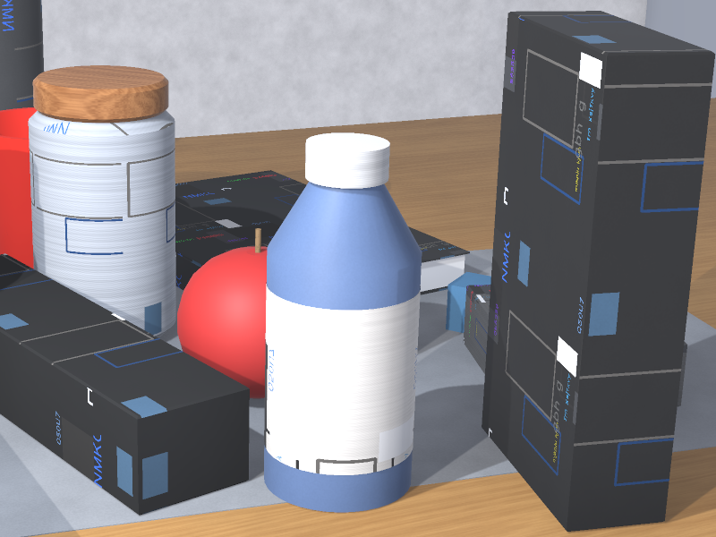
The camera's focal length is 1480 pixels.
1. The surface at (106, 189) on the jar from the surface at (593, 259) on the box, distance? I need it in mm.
It comes to 248 millimetres.
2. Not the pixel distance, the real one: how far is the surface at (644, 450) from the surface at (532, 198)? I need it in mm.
Approximately 101 millimetres.
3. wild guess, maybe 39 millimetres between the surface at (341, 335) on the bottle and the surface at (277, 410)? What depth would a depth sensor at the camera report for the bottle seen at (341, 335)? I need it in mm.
Looks like 518 millimetres.
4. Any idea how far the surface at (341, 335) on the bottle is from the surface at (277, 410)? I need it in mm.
About 43 millimetres, straight-line.
